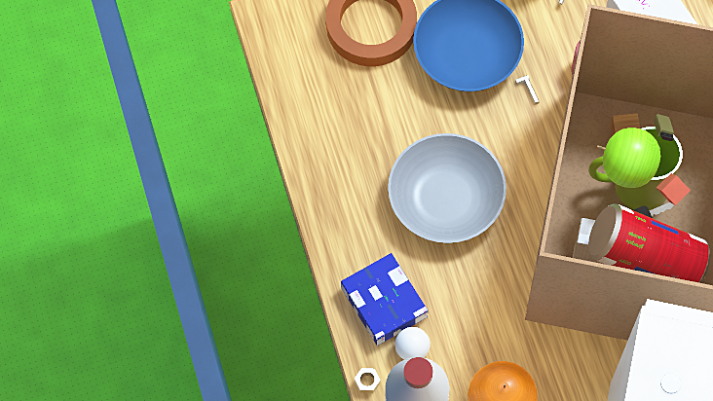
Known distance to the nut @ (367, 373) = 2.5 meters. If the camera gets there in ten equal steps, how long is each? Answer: That would be 0.25 meters.
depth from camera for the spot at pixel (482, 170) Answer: That's 2.6 meters.
